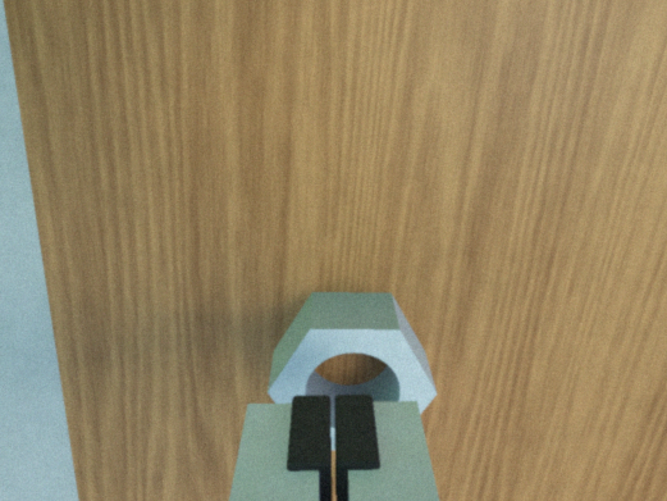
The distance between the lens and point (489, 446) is 18.1cm.
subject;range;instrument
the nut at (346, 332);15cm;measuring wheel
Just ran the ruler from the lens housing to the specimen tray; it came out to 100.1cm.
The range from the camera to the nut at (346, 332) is 15cm.
